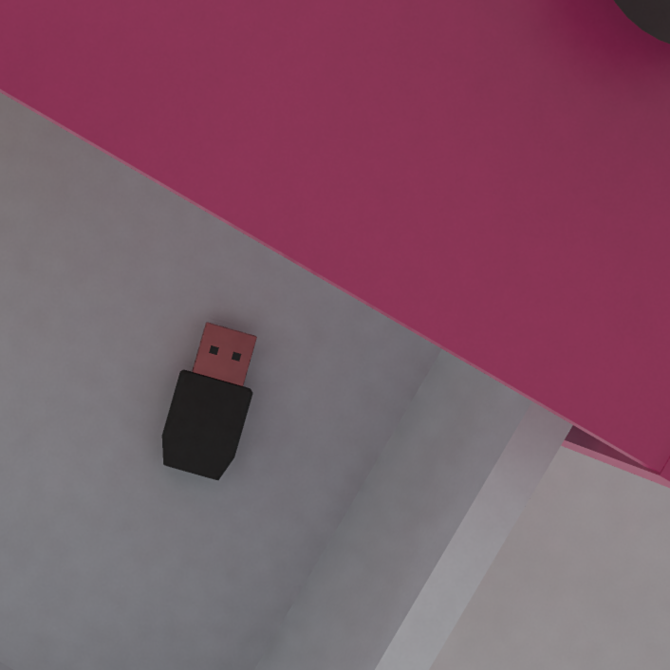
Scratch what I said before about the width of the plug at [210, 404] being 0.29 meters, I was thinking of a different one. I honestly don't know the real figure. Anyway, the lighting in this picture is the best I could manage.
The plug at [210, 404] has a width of 0.017 meters.
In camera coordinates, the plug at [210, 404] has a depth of 0.383 meters.
